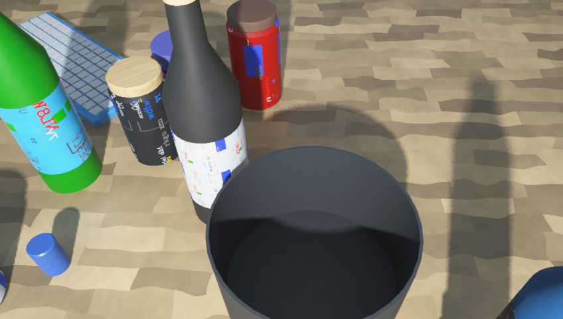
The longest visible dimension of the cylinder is 53 millimetres.
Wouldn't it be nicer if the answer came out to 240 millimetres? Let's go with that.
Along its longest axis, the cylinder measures 53 millimetres.
